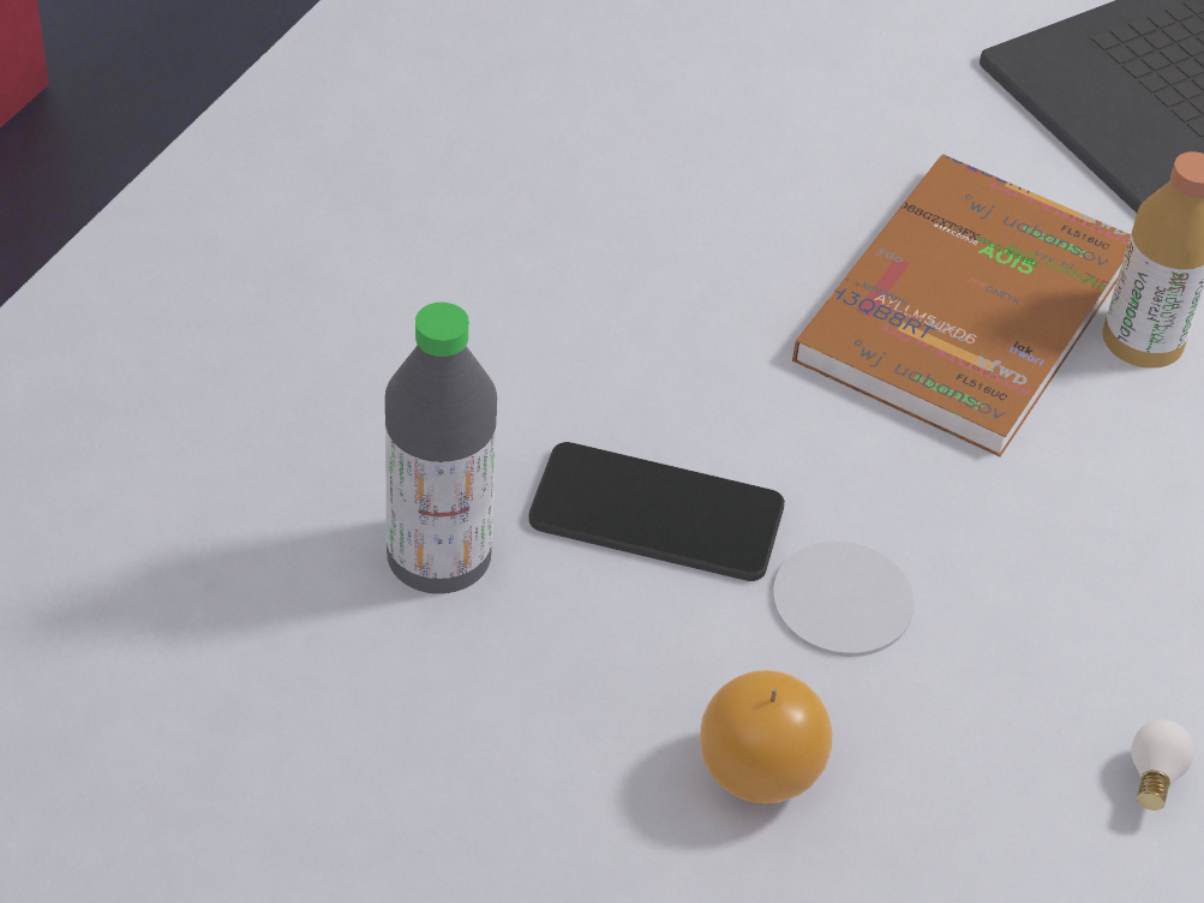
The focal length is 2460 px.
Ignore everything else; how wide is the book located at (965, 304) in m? Around 0.16 m
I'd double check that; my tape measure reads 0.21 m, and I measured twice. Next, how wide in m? 0.21 m
